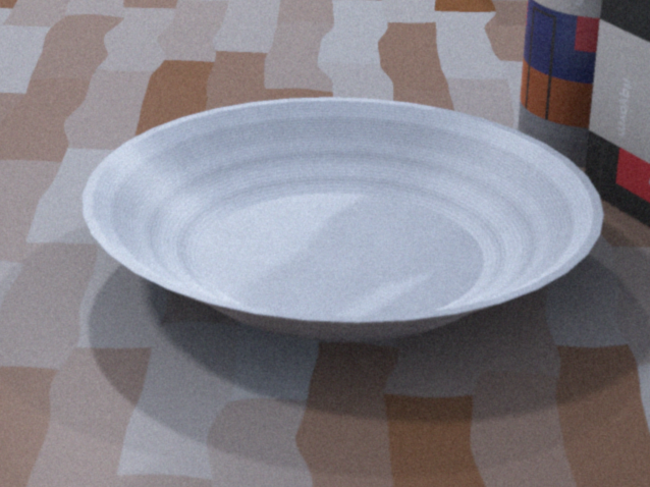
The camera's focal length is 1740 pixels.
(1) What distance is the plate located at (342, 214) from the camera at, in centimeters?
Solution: 56.4 cm
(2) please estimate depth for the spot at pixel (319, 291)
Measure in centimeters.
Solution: 51.6 cm
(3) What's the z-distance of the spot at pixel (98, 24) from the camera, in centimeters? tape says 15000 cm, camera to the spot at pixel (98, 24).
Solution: About 73 cm, going by the photo. Is 15000 cm a typo?
